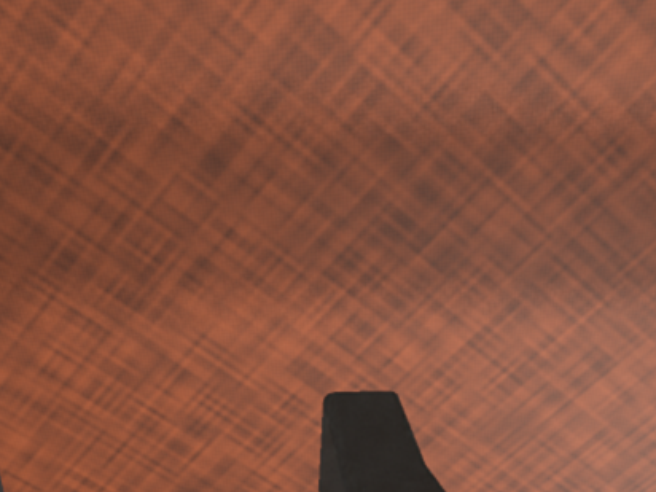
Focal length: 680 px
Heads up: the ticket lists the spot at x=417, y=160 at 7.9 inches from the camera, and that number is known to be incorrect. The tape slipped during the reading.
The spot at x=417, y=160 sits 11 inches from the camera.
